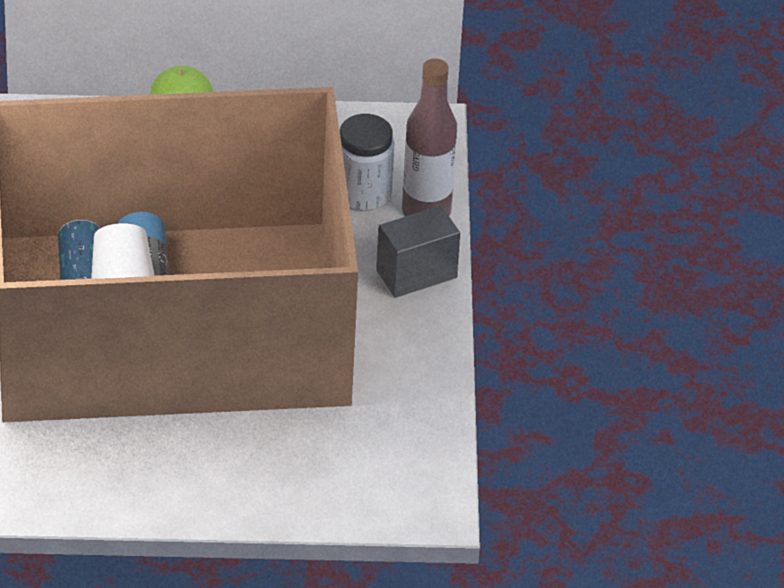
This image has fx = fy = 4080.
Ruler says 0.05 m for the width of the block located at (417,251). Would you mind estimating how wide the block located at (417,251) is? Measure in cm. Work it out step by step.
True span = 5.0 cm (given)
Answer: 5.0 cm
